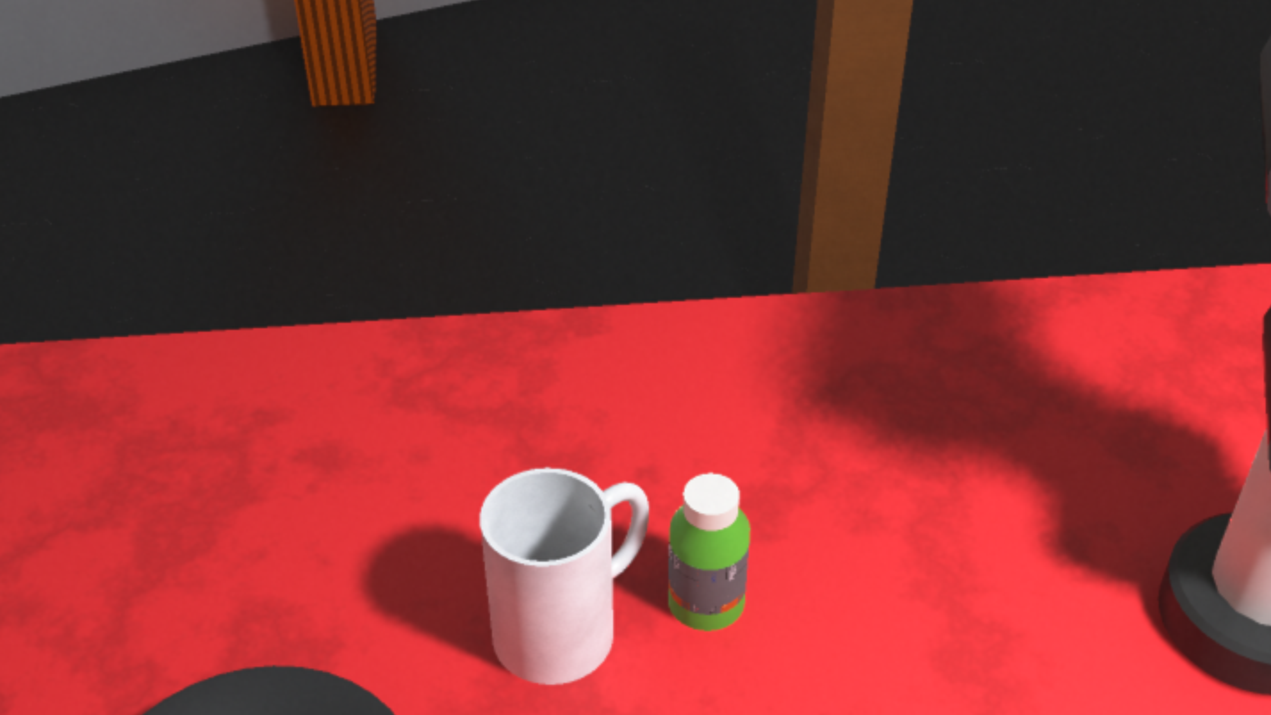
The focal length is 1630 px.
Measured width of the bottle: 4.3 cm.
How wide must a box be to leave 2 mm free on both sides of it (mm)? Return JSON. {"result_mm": 47}
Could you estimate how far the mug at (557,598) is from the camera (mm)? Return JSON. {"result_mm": 852}
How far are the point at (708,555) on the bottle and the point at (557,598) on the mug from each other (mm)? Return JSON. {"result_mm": 89}
